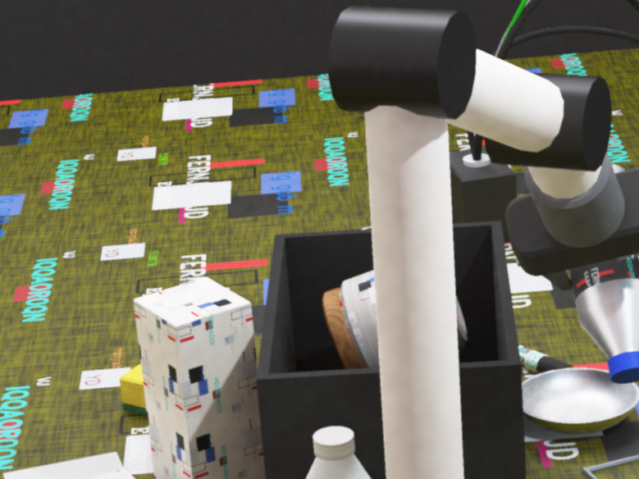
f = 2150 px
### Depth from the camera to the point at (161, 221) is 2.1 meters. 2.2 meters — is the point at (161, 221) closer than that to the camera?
Yes.

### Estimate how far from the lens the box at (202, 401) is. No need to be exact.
About 1.5 meters.

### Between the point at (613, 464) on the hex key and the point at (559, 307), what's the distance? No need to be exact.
About 0.3 meters.

